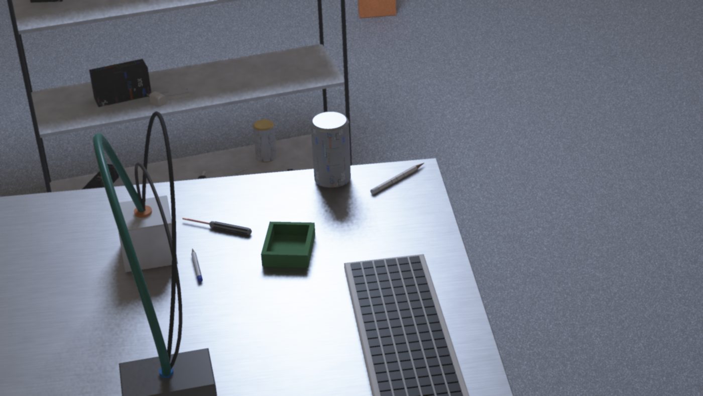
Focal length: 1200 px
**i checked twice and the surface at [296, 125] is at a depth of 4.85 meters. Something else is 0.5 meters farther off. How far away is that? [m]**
5.35 meters

